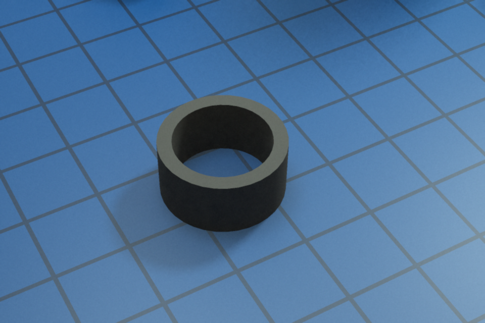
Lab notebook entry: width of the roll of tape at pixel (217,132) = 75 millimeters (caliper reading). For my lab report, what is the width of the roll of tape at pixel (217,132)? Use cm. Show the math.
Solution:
Physical size ~ 7.5 cm (your figure)
No estimate is needed, so the answer is 7.5 cm.
